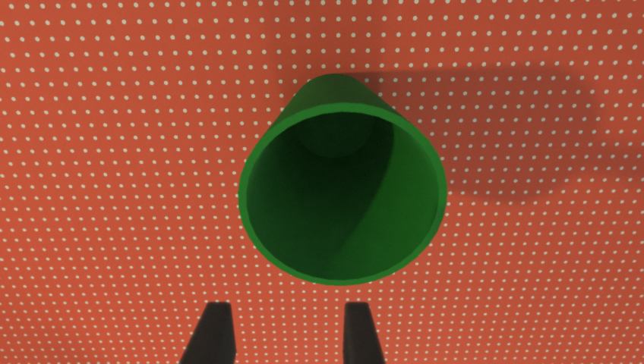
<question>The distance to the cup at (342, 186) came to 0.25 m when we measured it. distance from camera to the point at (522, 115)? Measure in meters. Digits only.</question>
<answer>0.27</answer>
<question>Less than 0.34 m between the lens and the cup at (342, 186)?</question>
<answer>yes</answer>
